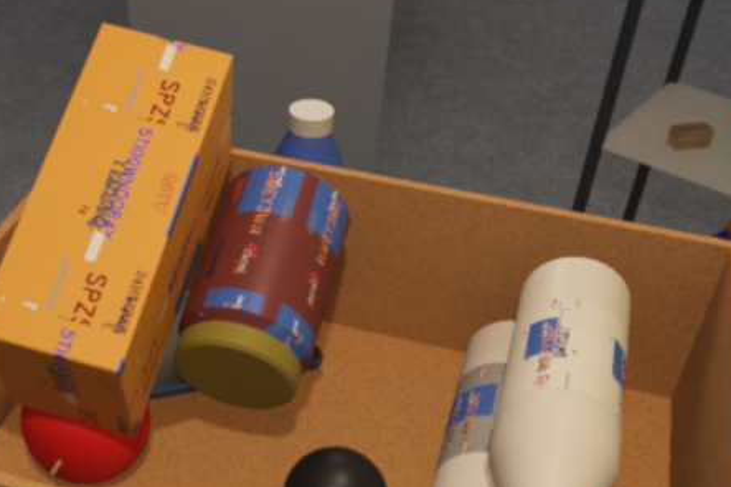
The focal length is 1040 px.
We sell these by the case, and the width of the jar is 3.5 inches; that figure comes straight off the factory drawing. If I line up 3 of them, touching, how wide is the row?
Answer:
10.5 inches
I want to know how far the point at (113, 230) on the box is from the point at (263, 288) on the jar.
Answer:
~4.6 inches
